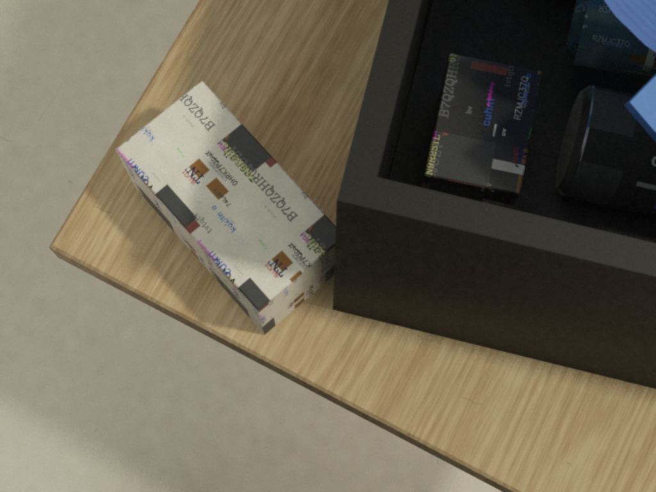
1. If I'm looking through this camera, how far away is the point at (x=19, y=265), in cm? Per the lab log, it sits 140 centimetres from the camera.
140 centimetres
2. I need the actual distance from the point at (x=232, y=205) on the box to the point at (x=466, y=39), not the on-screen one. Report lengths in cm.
20.8 centimetres
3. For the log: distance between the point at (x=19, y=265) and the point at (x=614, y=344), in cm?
96 centimetres
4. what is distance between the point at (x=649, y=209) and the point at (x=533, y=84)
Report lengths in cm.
10.1 centimetres
